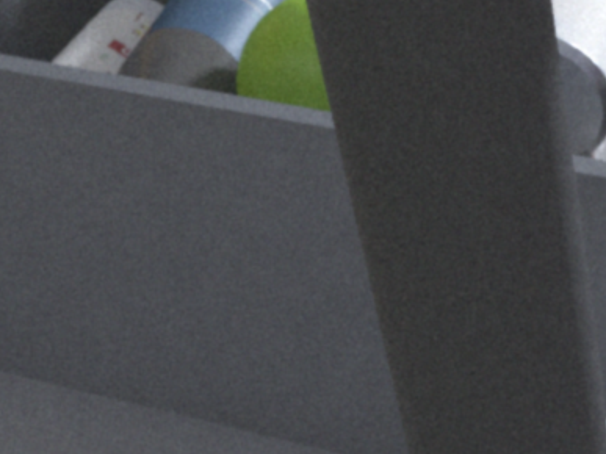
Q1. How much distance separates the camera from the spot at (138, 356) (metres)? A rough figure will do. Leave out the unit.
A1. 0.78

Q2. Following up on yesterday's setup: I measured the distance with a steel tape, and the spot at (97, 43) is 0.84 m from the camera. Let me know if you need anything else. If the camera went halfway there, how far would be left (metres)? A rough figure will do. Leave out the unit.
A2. 0.42

